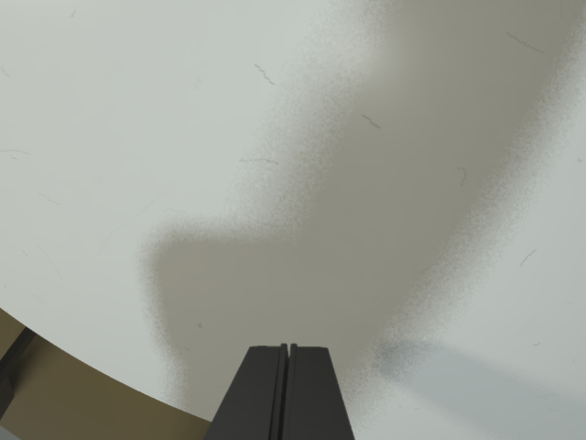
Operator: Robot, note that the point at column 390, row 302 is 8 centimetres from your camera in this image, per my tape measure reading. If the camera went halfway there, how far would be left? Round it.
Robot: 4 centimetres
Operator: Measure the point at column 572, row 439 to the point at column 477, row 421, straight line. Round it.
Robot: Roughly 9 centimetres
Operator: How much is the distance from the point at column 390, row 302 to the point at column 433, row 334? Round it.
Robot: Roughly 2 centimetres
